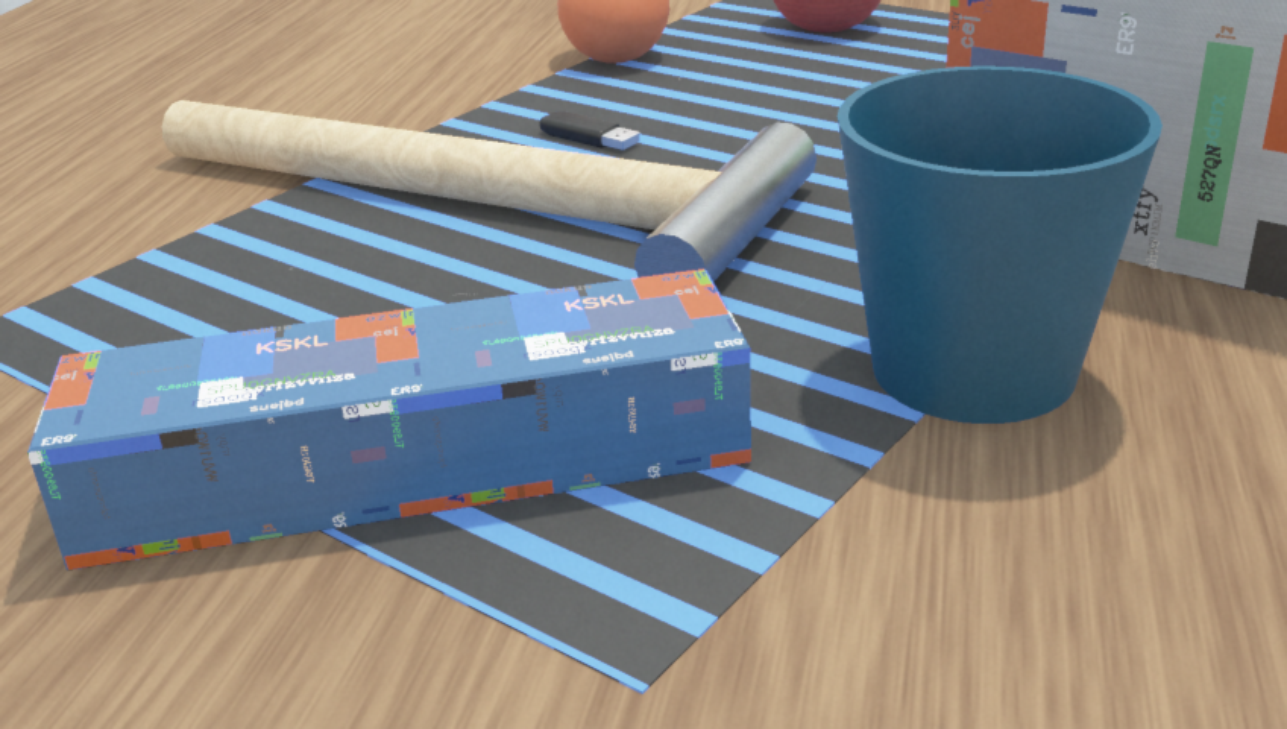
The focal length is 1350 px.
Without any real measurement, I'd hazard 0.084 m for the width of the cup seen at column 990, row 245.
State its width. Around 0.071 m
